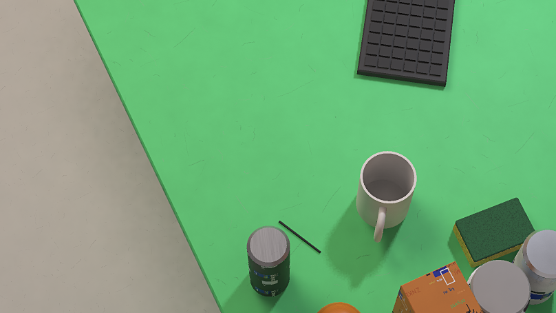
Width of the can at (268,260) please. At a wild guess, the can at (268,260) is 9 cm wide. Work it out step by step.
Distance from the camera ≈ 131.2 cm
Edge pixels: (248, 260), (289, 260)
Apparent span = 289 − 248 = 41 px
Focal length ≈ 1080 px
True span = distance from the camera × apparent span / focal length = 131.2 × 41 / 1080 = 5.0 cm
